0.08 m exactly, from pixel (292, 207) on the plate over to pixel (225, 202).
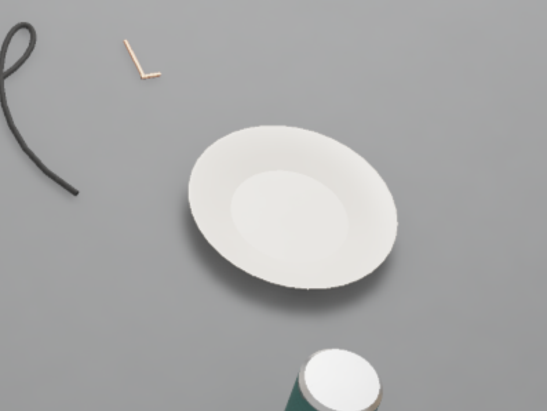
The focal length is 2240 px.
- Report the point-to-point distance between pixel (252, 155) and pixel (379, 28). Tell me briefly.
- 0.31 m
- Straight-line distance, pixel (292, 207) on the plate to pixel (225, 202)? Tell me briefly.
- 0.08 m
